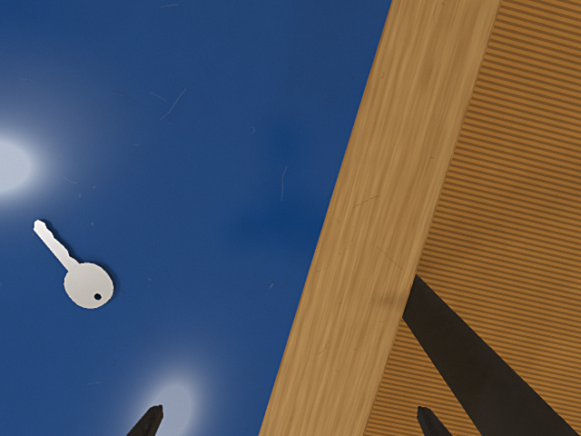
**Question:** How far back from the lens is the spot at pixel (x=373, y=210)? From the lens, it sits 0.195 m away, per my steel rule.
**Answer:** 0.195 m.

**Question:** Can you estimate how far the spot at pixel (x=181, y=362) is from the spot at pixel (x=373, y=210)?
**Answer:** 0.14 m.

